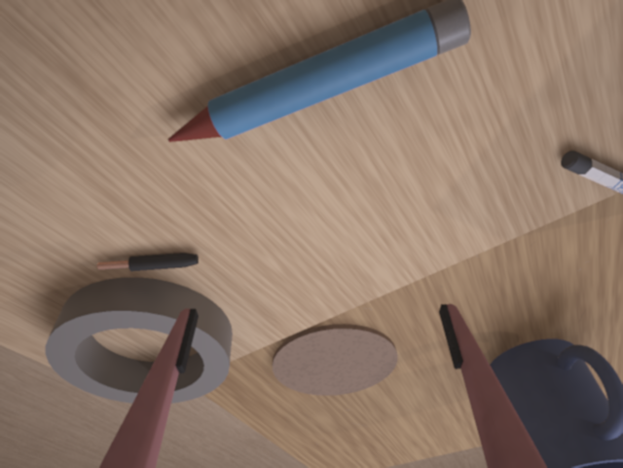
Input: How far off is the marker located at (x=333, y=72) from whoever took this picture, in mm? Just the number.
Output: 151
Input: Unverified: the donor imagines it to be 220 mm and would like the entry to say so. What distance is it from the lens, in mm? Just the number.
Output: 151
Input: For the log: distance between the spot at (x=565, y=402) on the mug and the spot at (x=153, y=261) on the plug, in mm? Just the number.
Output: 279
